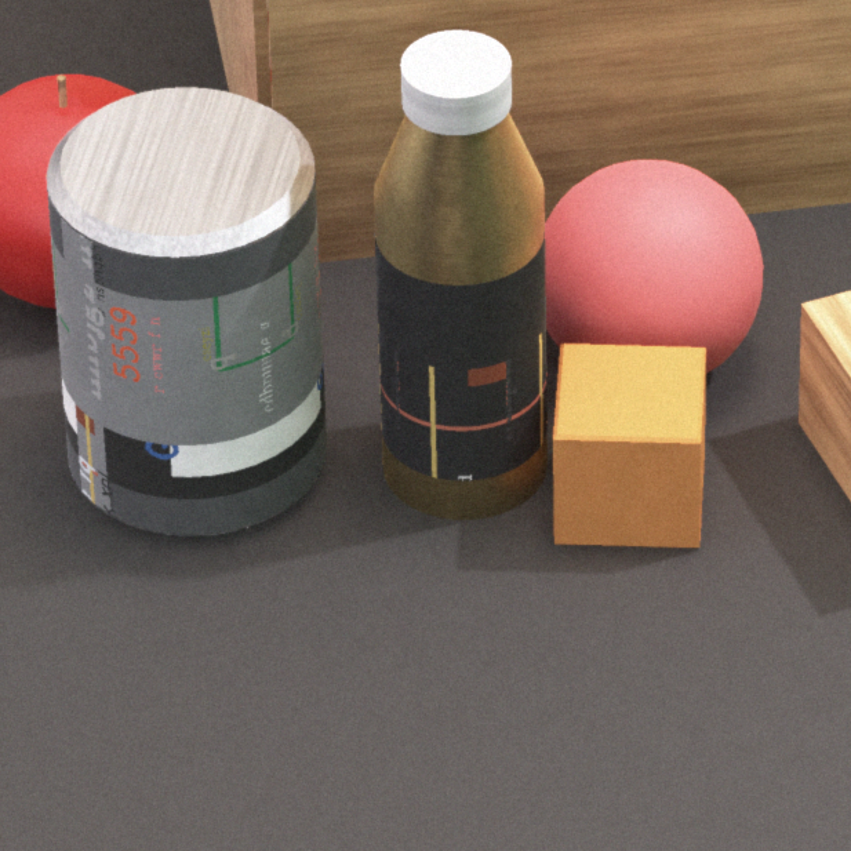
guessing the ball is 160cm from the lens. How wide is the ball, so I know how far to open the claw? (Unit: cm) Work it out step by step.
Depth ≈ 180.7 cm
Edge pixels: (545, 242), (762, 280)
Apparent size = √((762 − 545)² + (280 − 242)²) = 220 px
Focal length ≈ 6290 px
Real size = depth × apparent size ÷ focal length = 180.7 × 220 ÷ 6290 = 6.3 cm
